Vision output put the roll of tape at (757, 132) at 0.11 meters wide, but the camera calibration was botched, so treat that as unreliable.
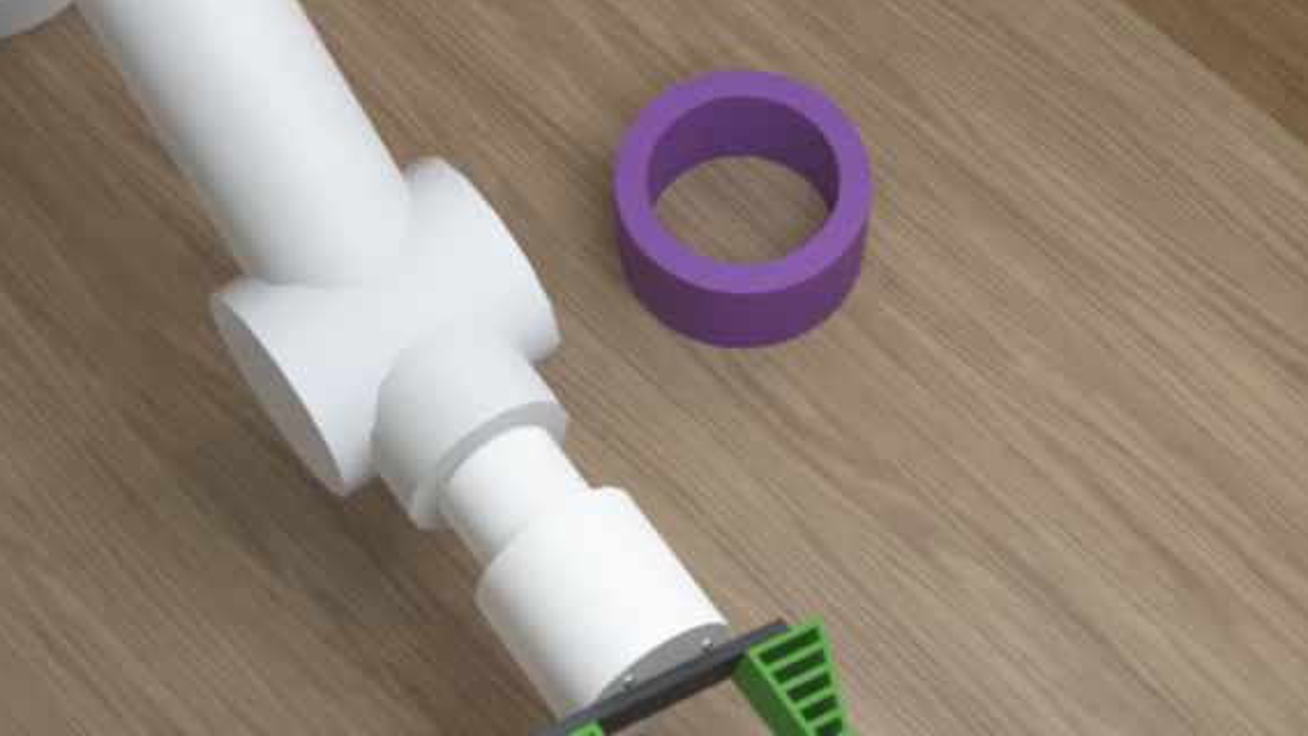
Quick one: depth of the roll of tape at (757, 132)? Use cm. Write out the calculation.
Real size: about 9.8 cm
Endpoints: (617, 208), (868, 208)
Size in pixels = 868 - 617 = 251 px
Focal length: about 2880 px
Depth = focal length * real size / size in pixels = 2880 * 9.8 / 251 = 112.4 cm
